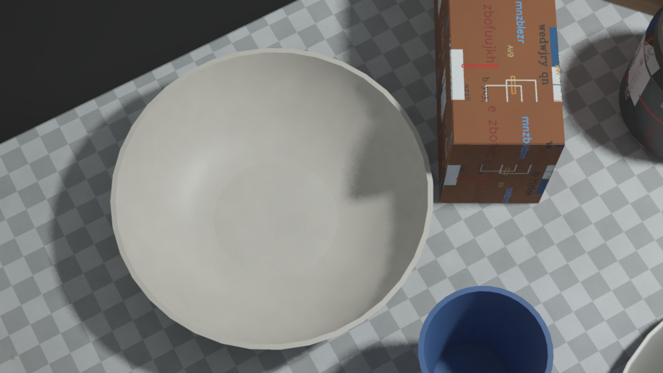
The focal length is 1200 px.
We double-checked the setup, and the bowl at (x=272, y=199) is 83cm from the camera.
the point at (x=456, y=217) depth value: 83cm
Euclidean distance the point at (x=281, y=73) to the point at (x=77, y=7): 130cm
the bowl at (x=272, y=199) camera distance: 83cm
